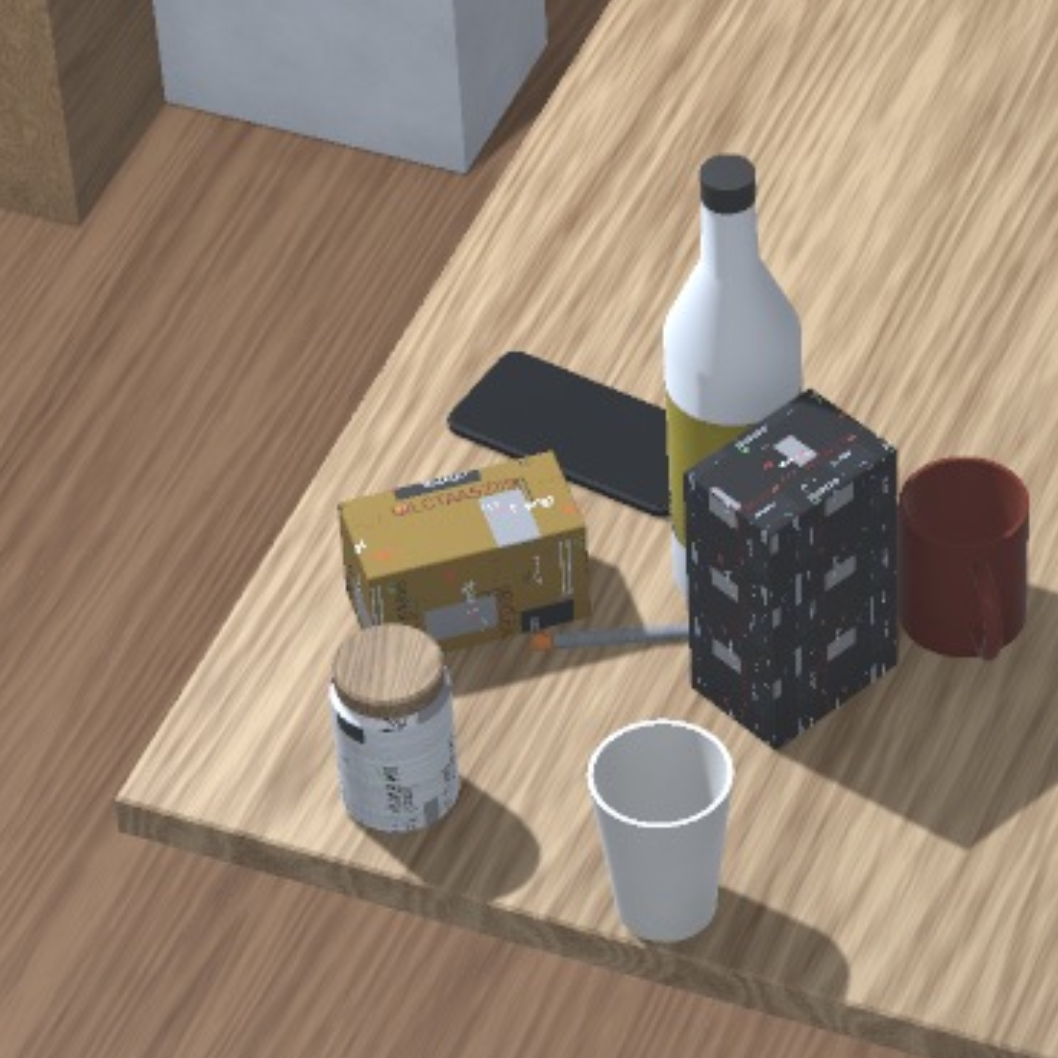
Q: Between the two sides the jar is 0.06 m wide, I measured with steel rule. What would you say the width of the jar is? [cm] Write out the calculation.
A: Physical size ≈ 6.0 cm (your figure)
There's nothing to calculate: the width is 6.0 cm.
